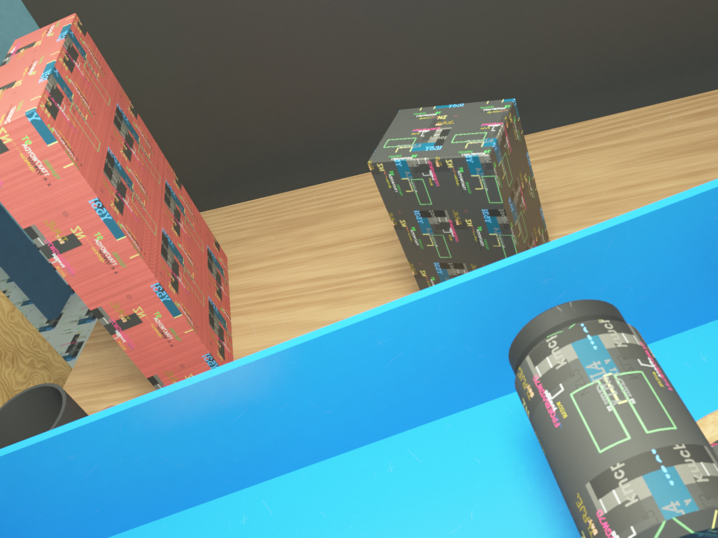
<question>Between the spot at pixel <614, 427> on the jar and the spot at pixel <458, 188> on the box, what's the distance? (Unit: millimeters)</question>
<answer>219</answer>
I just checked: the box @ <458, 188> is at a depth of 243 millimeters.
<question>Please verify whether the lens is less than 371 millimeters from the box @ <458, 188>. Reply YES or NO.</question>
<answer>YES.</answer>
